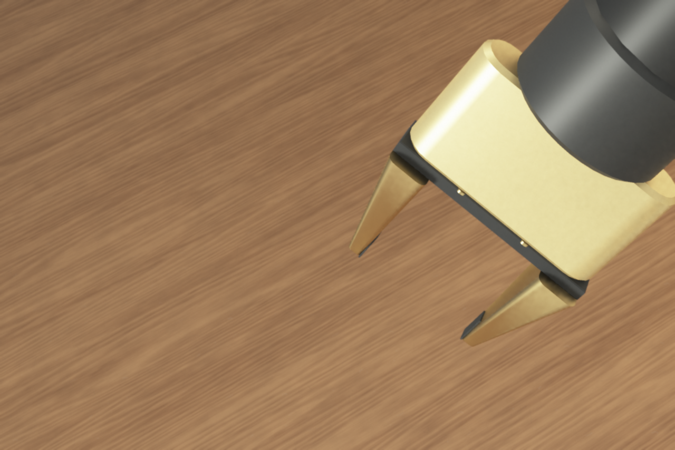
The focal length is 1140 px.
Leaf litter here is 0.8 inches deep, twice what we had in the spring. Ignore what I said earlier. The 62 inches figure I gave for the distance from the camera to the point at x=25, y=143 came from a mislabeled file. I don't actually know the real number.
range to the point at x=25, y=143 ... 85.3 inches
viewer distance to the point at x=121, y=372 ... 67.6 inches
